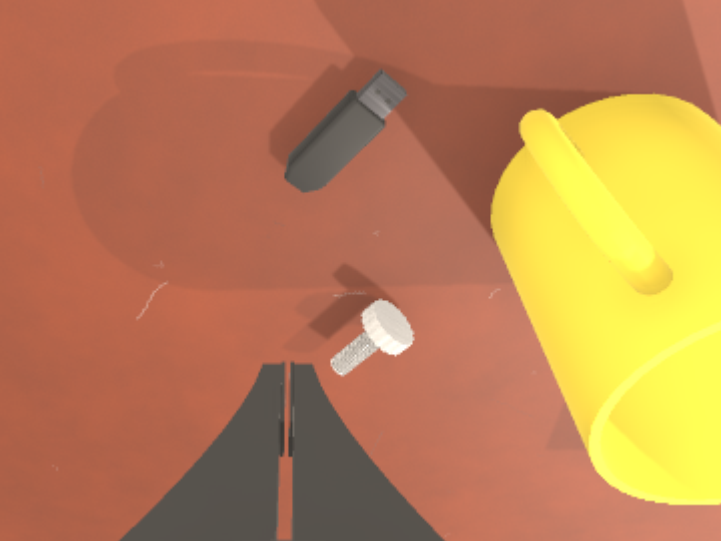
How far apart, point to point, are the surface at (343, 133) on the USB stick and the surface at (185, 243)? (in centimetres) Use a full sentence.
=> The direct distance between the surface at (343, 133) on the USB stick and the surface at (185, 243) works out to 8.4 cm.
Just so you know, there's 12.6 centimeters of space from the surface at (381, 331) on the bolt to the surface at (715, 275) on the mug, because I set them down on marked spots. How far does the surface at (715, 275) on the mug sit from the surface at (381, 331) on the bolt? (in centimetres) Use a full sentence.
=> The vector from the surface at (381, 331) on the bolt to the surface at (715, 275) on the mug has a length of 12.6 cm.
